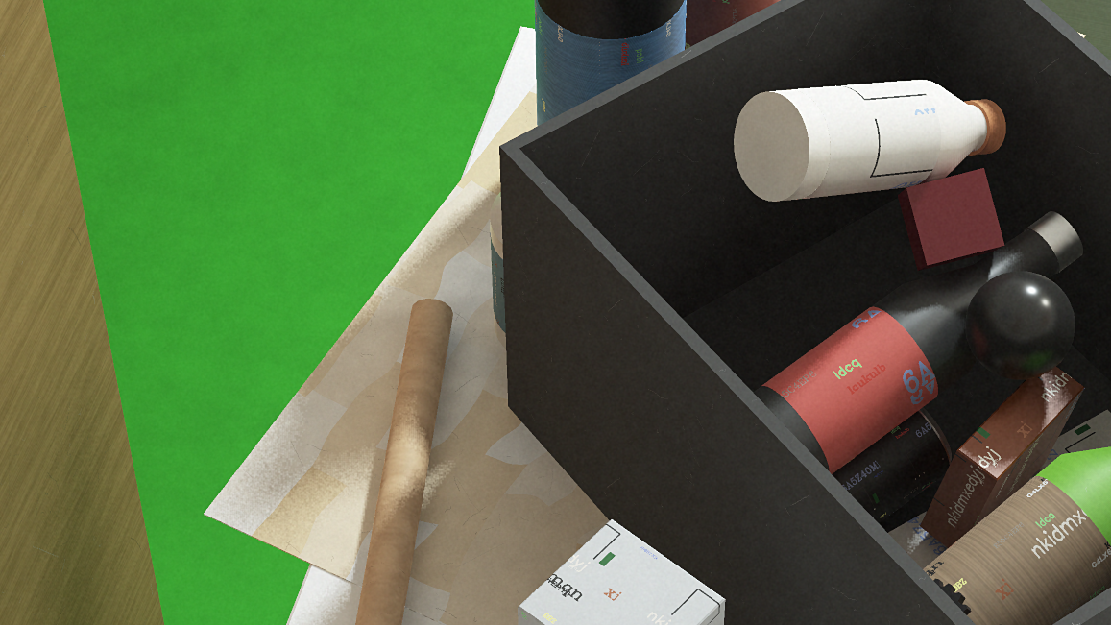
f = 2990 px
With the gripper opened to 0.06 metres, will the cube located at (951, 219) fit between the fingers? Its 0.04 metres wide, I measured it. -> Yes
